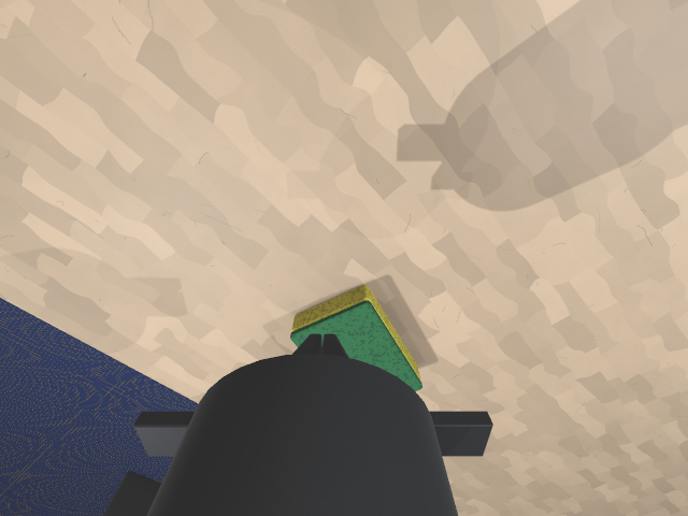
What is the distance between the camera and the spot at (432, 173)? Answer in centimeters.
22.6
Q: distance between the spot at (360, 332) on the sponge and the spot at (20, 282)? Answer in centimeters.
29
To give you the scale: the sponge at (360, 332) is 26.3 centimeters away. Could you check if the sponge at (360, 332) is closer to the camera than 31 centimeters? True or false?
True.
